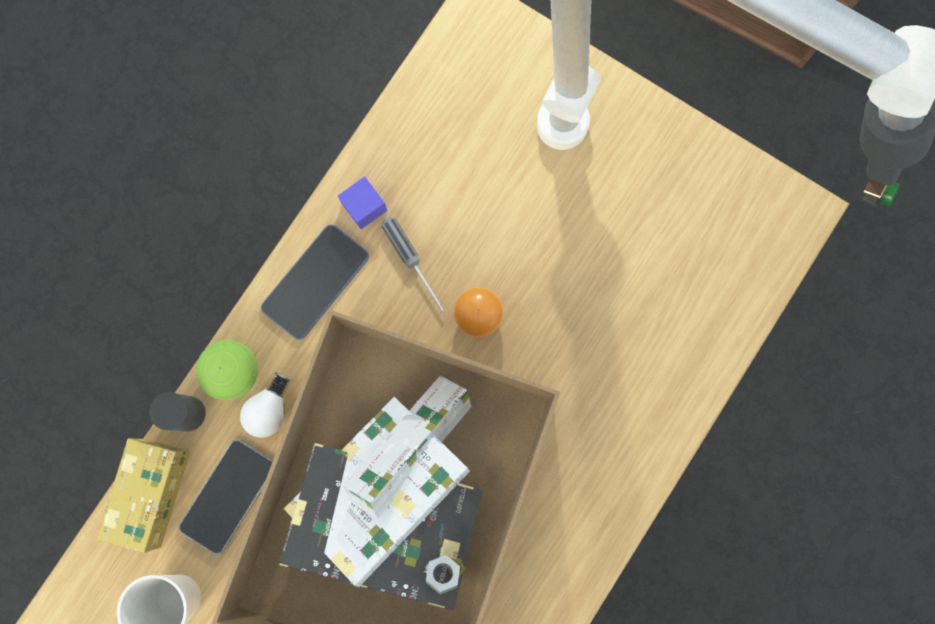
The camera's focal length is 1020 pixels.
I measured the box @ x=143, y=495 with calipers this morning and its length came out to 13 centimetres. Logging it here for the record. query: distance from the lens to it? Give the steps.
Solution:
Real span = 13.0 cm (your figure)
Endpoints: (127, 547), (159, 442)
Apparent span = sqrt((159 - 127)^2 + (547 - 442)^2) = 110 px
Depth = focal length * real span / apparent span = 1020 * 13.0 / 110 = 120.5 cm
